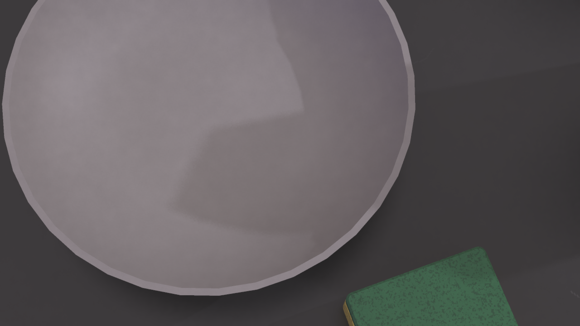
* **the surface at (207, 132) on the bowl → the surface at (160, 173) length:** 30 millimeters
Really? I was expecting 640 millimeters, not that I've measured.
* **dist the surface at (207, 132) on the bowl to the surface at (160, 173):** 30 millimeters
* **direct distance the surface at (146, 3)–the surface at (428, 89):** 145 millimeters
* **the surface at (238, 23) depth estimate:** 426 millimeters
